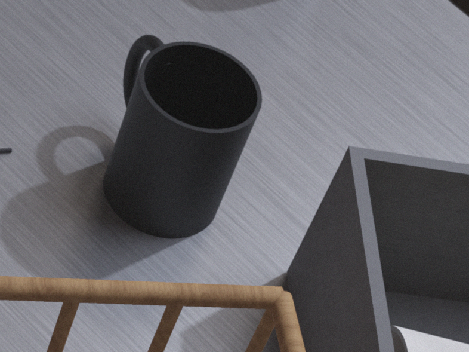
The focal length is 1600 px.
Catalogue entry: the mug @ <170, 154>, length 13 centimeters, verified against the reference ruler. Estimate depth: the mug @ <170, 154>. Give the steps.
True size = 13.0 cm (your figure)
Opposite edges: (164, 238), (200, 43)
Size in pixels = √((200 − 164)² + (238 − 43)²) = 198 px
Distance = focal length × true size / size in pixels = 1600 × 13.0 / 198 = 105.1 cm
